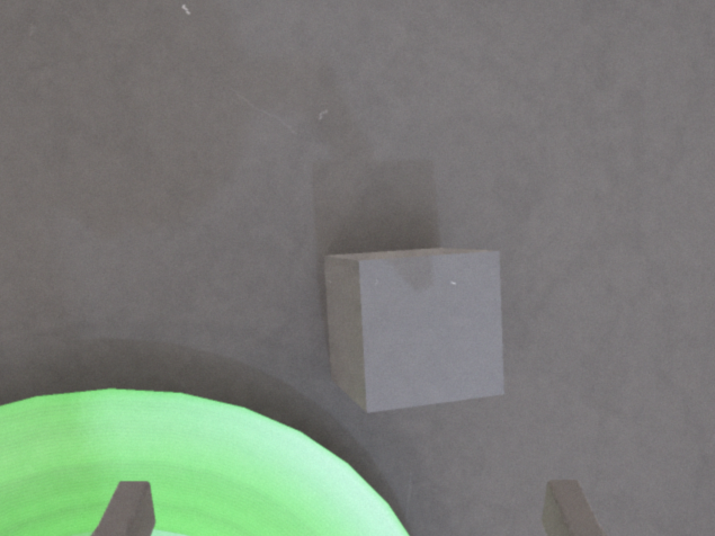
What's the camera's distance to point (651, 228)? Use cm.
27.4 cm.

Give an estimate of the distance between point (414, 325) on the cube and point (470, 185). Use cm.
7.8 cm.

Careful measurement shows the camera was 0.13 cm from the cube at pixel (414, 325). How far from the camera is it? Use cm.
That 0.13 cm doesn't fit this picture. I'd estimate 19.6 cm.

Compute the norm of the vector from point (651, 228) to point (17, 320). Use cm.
24.9 cm.

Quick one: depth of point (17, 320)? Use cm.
20.8 cm.

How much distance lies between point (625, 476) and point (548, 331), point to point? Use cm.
7.6 cm.

